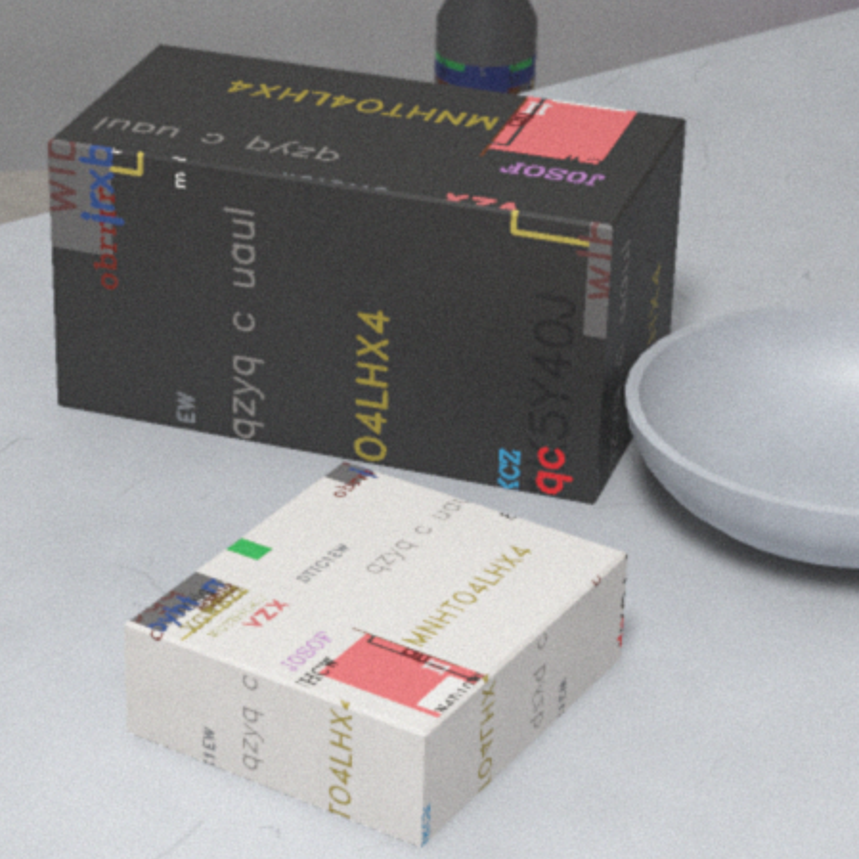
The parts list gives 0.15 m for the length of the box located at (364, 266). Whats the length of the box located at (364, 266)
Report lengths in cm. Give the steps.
True span = 15.0 cm (as stated)
No estimate is needed, so the answer is 15.0 cm.
